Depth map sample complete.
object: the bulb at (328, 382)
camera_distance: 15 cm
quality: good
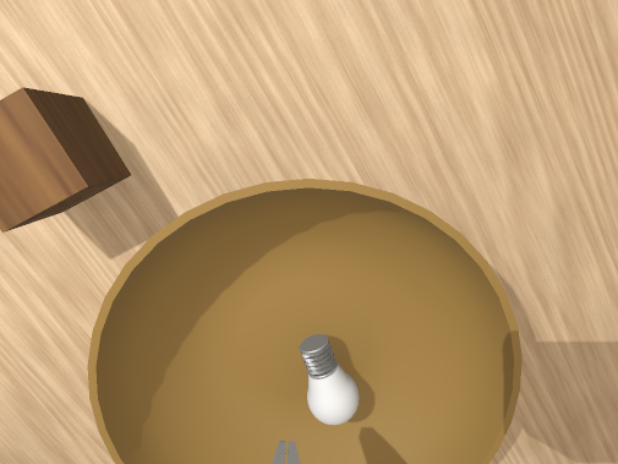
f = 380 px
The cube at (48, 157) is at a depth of 11 cm.
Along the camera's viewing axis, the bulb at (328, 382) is 15 cm out.
